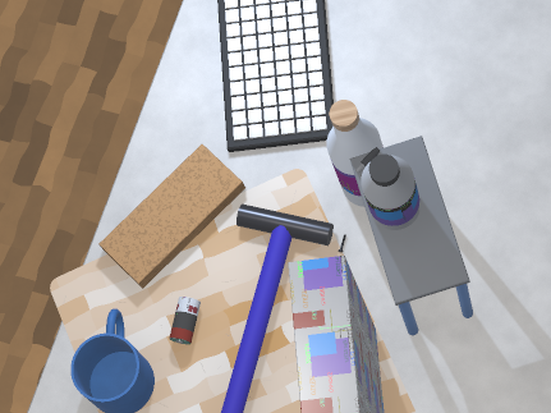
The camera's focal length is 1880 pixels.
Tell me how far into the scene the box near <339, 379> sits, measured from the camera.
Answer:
1.83 m
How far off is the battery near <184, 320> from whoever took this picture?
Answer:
2.16 m
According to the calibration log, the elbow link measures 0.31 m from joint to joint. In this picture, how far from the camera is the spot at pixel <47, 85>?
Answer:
3.26 m
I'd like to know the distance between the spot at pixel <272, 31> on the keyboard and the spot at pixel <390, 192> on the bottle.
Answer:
0.44 m
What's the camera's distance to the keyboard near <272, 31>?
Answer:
2.26 m
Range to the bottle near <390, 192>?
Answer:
1.89 m
